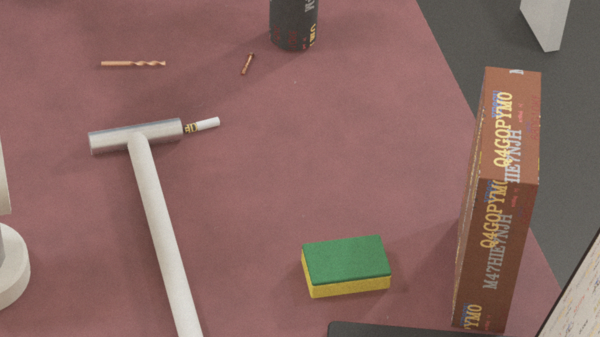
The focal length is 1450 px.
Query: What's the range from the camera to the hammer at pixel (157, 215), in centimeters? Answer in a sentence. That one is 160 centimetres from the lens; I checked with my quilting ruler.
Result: The camera sees the hammer at pixel (157, 215) at a depth of 160 cm.
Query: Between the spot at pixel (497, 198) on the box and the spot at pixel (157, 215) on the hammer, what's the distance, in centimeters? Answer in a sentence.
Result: Going straight from the spot at pixel (497, 198) on the box to the spot at pixel (157, 215) on the hammer covers 41 cm.
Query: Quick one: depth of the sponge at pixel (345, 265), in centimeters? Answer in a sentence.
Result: Measured from the camera, the sponge at pixel (345, 265) is 156 cm away.
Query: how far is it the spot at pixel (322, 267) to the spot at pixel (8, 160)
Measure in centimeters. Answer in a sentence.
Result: The spot at pixel (322, 267) and the spot at pixel (8, 160) are 40 cm apart.
